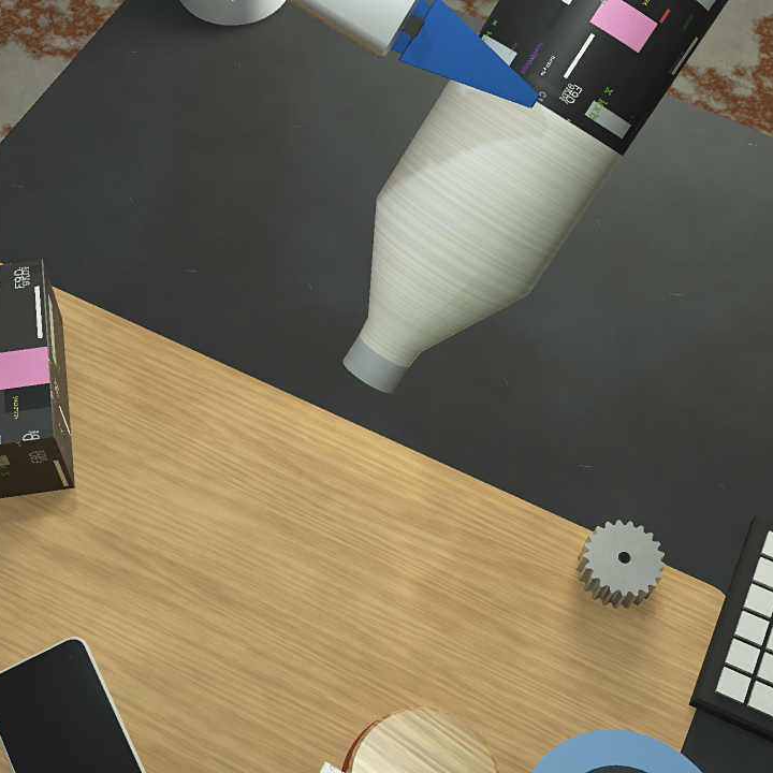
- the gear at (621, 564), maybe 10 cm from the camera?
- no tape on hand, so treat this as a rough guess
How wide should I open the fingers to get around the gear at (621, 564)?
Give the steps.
Depth ≈ 75.9 cm
Opposite edges: (586, 541), (654, 586)
Apparent size = sqrt((654 - 586)^2 + (586 - 541)^2) = 82 px
Focal length ≈ 1250 px
Real size = depth * apparent size / focal length = 75.9 * 82 / 1250 = 5.0 cm
